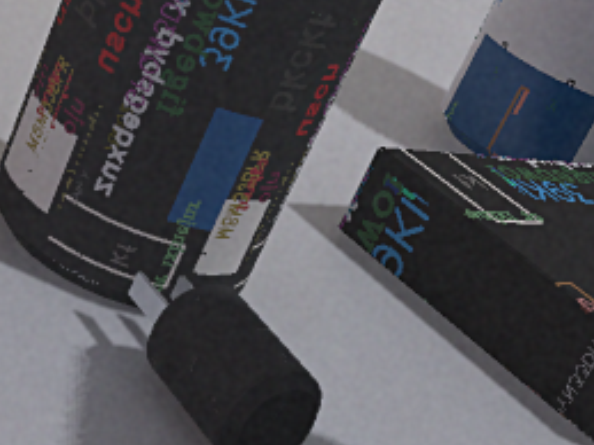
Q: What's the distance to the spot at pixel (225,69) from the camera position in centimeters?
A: Depth: 36.8 cm.
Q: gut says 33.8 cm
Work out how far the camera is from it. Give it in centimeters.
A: Roughly 36.8 cm.
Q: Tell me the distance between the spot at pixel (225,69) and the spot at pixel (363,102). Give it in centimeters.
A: Close to 28.6 cm.
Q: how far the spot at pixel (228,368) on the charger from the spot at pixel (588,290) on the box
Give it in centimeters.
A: About 15.3 cm apart.
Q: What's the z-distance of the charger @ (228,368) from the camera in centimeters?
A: Maybe 34.3 cm.
